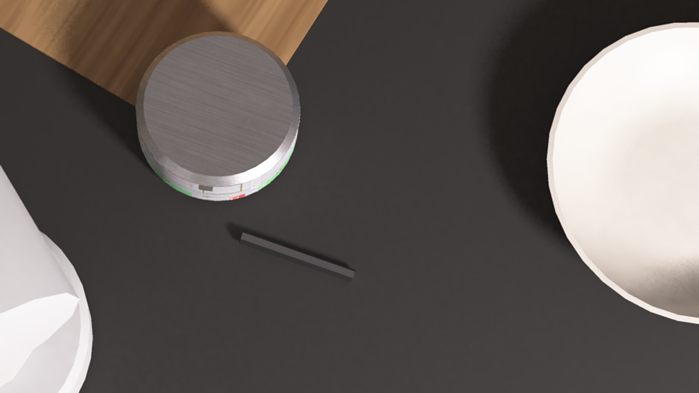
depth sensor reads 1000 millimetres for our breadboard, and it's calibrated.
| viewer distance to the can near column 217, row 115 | 907 millimetres |
